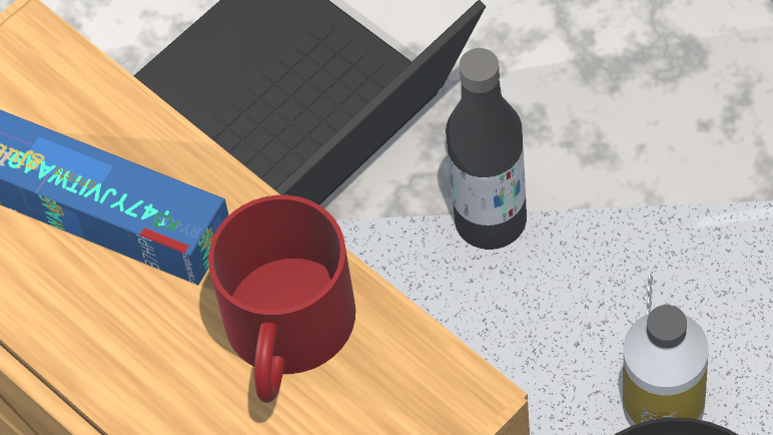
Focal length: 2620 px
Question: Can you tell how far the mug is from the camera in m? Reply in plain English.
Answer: The distance from the camera to the mug is 1.63 m.

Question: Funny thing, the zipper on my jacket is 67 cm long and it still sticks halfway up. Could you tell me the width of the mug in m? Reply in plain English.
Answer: For the mug, the width is 0.08 m.

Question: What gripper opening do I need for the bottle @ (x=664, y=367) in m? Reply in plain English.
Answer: The width of the bottle @ (x=664, y=367) is 0.06 m.

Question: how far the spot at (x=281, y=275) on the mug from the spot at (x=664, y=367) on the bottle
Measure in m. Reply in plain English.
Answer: In the real scene, the spot at (x=281, y=275) on the mug and the spot at (x=664, y=367) on the bottle are separated by 0.43 m, point to point.

